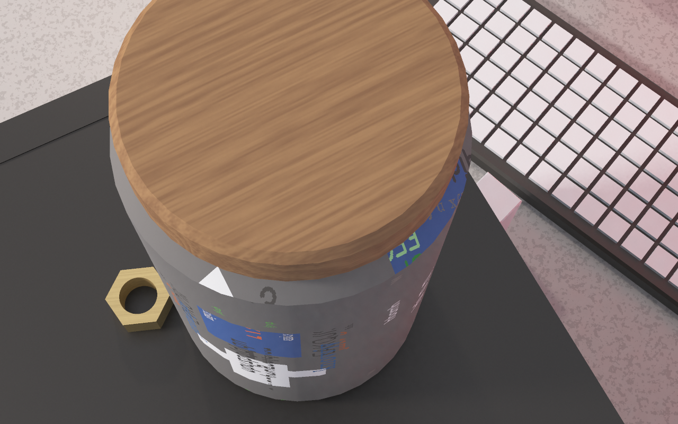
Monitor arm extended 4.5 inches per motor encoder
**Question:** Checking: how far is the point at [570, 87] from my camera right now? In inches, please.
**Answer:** Maybe 26.9 inches.

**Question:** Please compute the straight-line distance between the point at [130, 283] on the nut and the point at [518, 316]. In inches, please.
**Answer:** They're about 5.3 inches apart.

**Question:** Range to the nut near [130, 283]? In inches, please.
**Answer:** I'd estimate 12.9 inches.

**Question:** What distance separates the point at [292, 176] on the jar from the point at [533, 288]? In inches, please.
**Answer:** About 6.6 inches apart.

